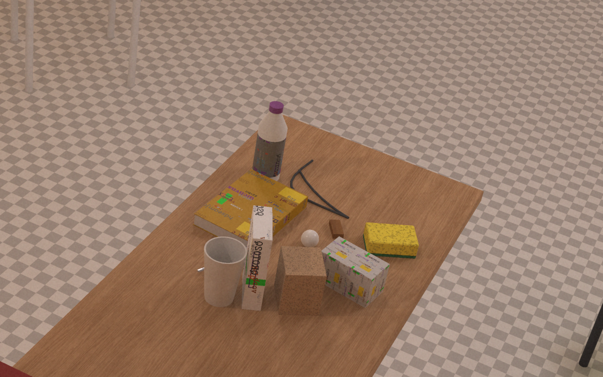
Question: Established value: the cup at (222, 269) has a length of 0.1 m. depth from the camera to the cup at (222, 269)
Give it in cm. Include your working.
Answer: True size = 10.0 cm (as stated)
Edge pixels: (225, 236), (225, 306)
Size in pixels = 306 − 236 = 70 px
Focal length ≈ 1130 px
Depth = focal length × true size ÷ size in pixels = 1130 × 10.0 ÷ 70 = 161.4 cm
